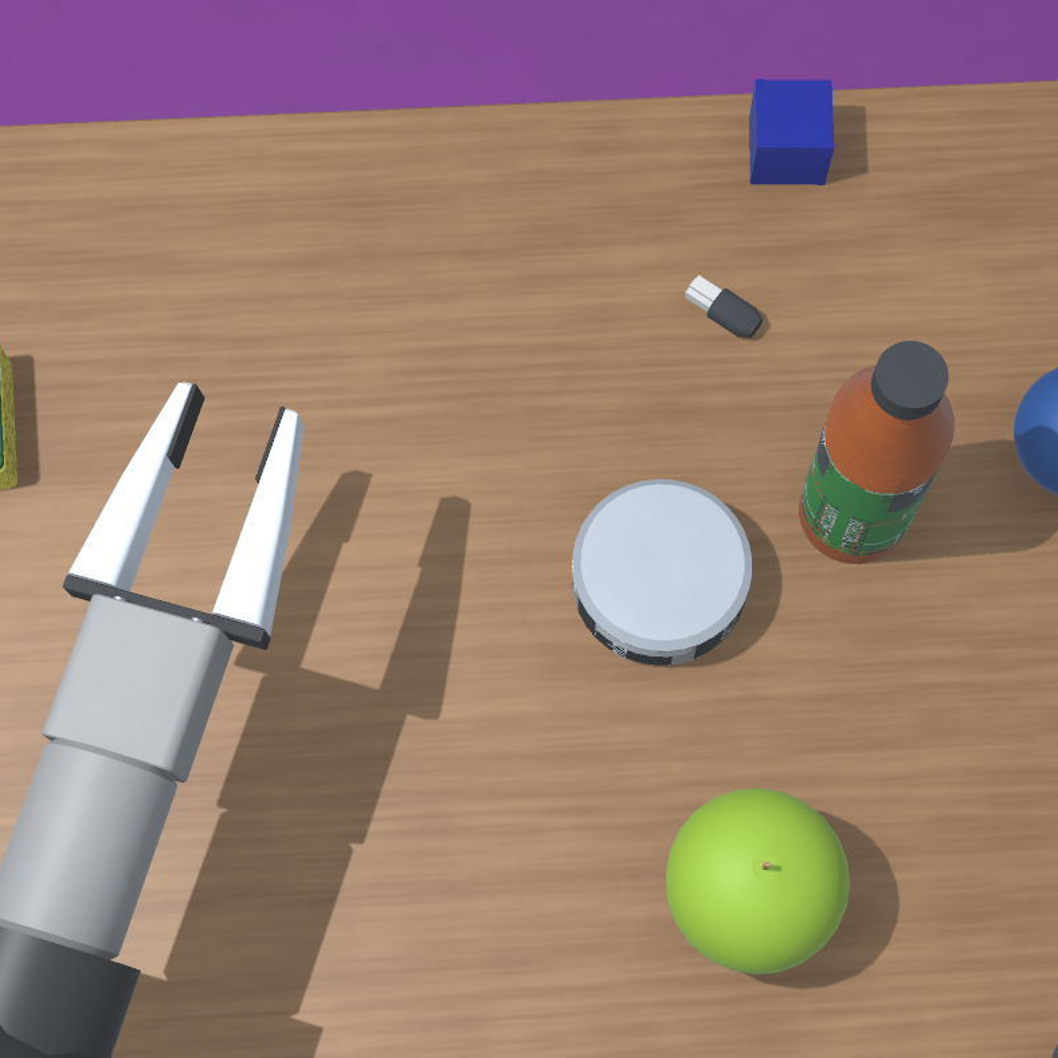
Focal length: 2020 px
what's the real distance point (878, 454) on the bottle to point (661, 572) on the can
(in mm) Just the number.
135
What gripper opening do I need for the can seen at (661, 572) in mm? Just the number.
84
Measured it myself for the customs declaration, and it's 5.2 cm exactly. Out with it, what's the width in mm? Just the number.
52
